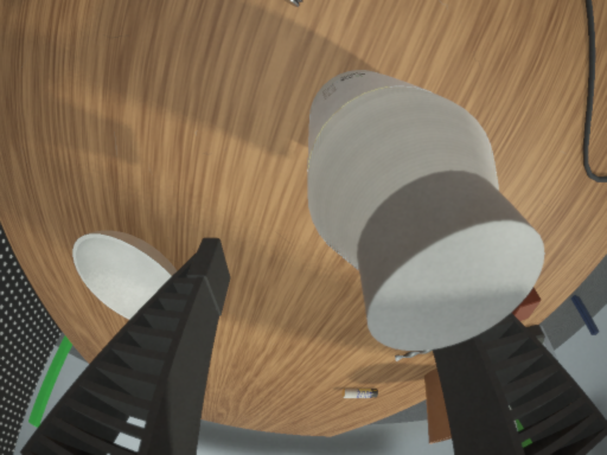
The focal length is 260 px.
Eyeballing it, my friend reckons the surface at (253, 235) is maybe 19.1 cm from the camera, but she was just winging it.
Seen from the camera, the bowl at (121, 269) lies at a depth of 17.4 cm.
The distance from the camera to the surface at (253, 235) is 15.4 cm.
